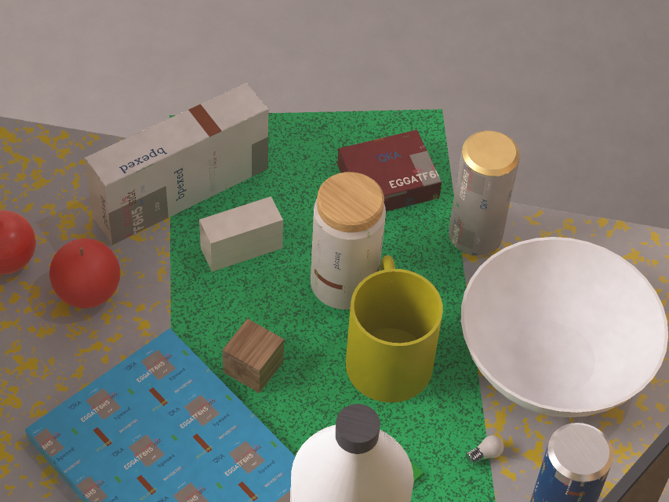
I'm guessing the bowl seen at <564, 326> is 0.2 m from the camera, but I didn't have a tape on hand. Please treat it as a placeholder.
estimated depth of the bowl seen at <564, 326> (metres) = 1.49
